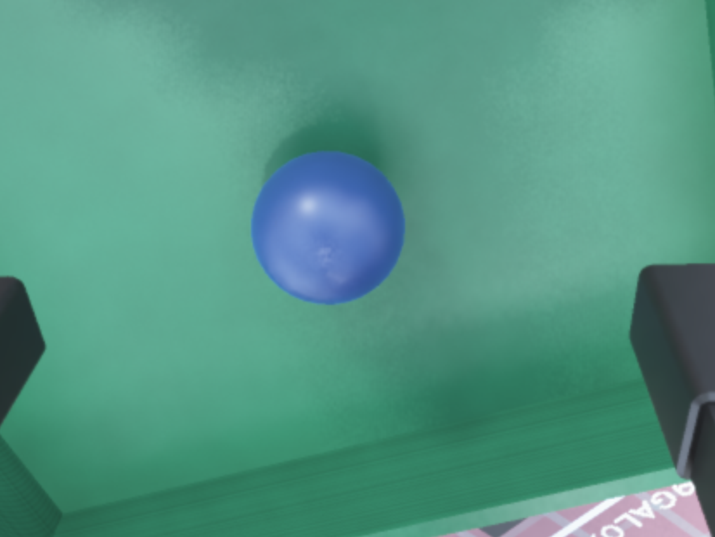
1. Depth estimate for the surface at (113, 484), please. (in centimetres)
Approximately 26.1 centimetres.
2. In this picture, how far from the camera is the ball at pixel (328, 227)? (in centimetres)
Roughly 16.7 centimetres from the viewpoint.
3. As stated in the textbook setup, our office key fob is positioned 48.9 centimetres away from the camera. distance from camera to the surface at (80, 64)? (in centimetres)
18.3 centimetres or so.
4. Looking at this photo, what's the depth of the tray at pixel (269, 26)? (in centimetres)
About 17.7 centimetres.
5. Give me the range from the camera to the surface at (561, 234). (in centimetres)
The surface at (561, 234) sits about 20.4 centimetres away.
